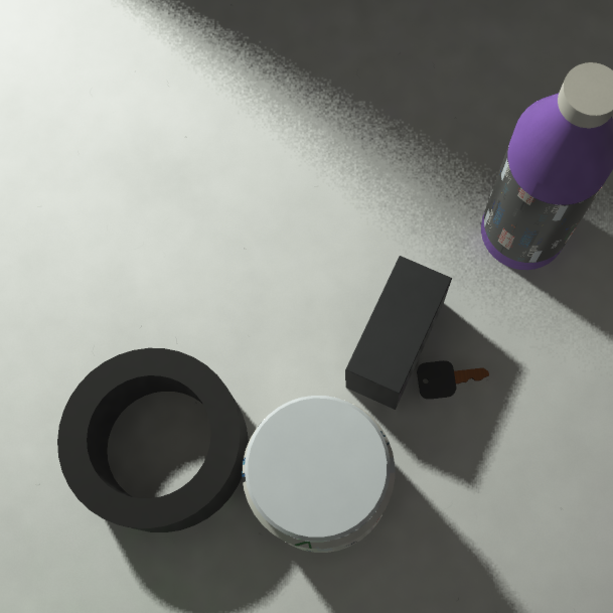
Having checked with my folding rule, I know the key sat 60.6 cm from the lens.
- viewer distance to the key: 60.6 cm
